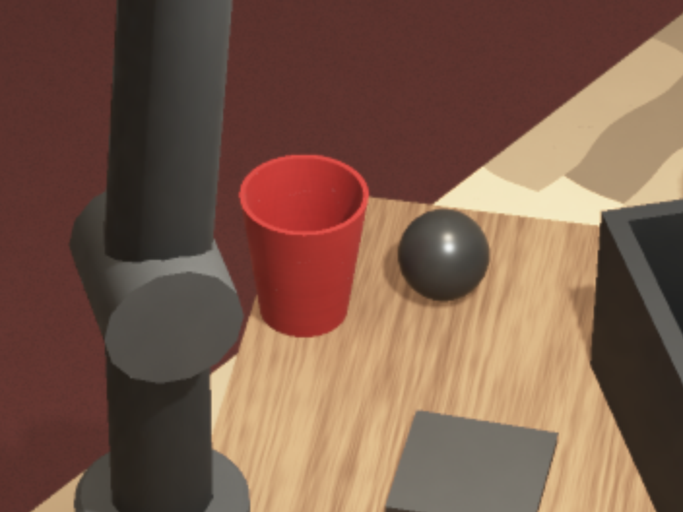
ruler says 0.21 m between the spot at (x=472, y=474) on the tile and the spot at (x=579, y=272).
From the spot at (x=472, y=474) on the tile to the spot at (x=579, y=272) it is 0.21 m.
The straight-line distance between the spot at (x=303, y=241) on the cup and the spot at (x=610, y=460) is 0.23 m.
